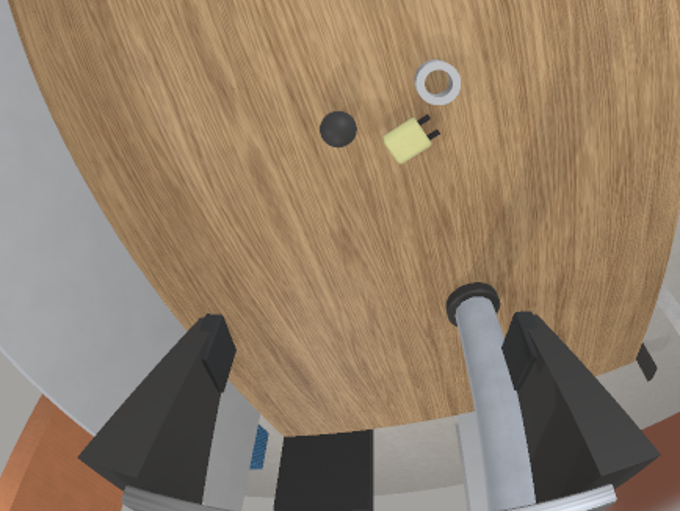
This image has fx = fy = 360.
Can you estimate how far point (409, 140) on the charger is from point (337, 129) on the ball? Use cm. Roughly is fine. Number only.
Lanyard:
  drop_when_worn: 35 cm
9
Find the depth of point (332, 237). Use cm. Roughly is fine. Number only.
51
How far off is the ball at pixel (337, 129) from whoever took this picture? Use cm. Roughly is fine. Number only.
38
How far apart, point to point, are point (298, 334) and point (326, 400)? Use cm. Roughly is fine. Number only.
23
